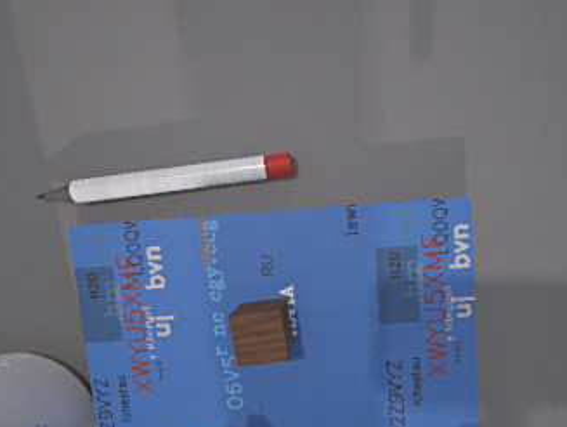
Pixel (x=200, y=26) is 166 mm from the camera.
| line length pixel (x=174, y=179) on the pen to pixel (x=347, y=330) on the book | 87 mm. |
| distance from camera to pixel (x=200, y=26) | 166 mm. |
